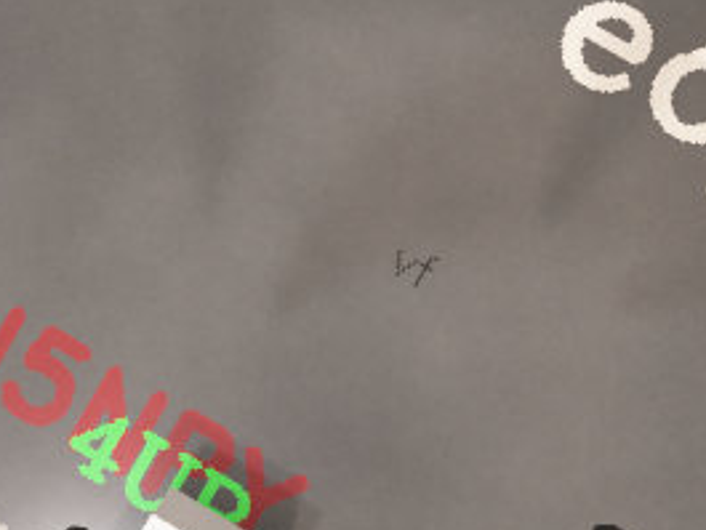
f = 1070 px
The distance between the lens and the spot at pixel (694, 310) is 241 millimetres.
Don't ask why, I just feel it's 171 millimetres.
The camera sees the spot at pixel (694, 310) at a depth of 241 millimetres.
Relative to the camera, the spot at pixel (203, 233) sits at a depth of 237 millimetres.
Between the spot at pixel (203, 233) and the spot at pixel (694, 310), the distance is 109 millimetres.
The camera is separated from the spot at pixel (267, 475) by 236 millimetres.
